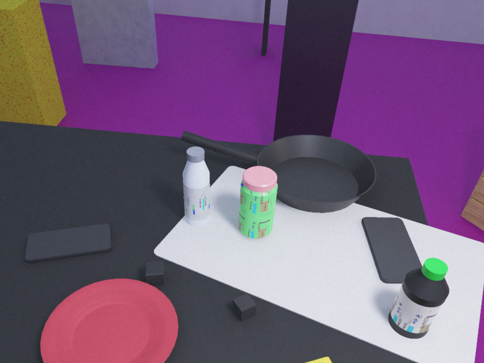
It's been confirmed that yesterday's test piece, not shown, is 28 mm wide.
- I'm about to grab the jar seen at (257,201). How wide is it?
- about 60 mm
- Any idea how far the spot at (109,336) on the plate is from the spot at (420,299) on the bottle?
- about 442 mm
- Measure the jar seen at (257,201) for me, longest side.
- about 128 mm
